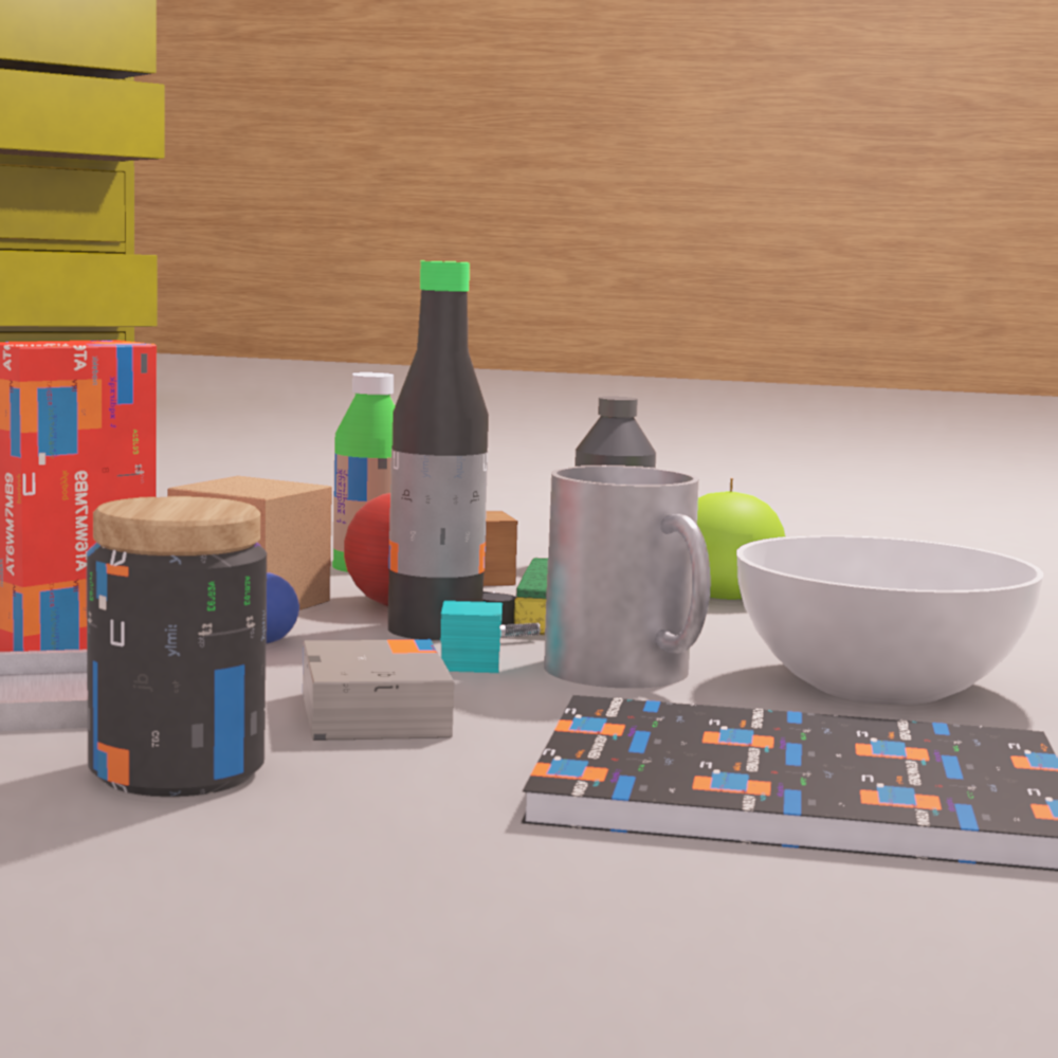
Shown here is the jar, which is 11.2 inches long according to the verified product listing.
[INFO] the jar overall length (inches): 11.2
